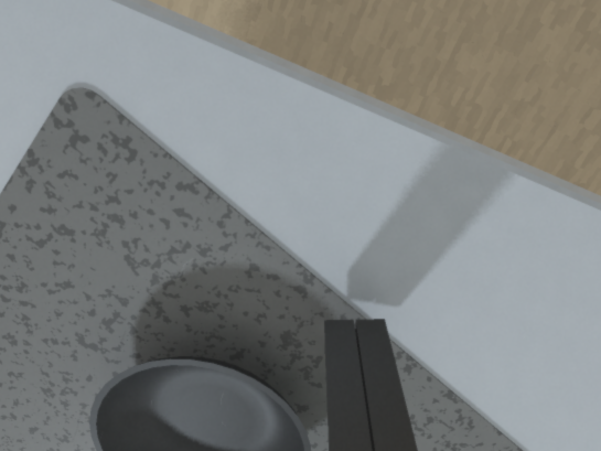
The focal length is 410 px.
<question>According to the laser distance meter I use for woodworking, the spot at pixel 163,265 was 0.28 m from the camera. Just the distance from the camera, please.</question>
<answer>0.28 m</answer>
